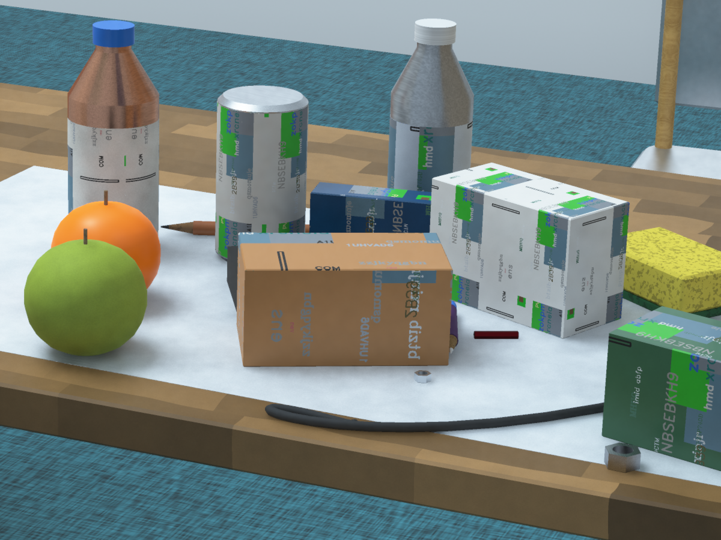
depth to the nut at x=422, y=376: 1.5 m
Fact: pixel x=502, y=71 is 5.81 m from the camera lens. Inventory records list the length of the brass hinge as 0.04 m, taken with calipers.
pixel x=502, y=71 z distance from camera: 5.81 m
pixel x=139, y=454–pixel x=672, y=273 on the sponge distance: 2.04 m
